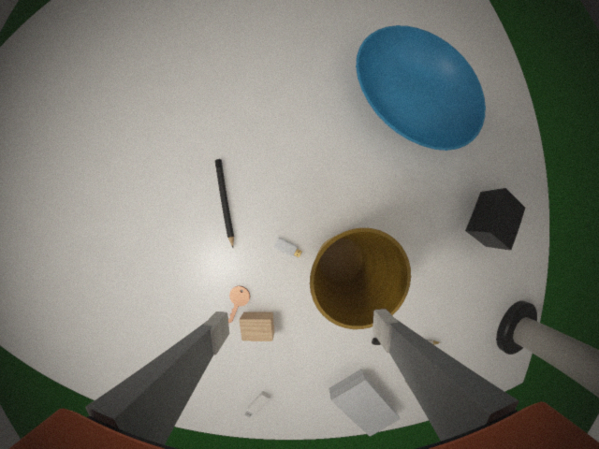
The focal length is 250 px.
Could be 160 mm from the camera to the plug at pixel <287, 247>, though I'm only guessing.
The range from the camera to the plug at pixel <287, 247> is 278 mm.
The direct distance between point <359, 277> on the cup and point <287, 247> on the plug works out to 86 mm.
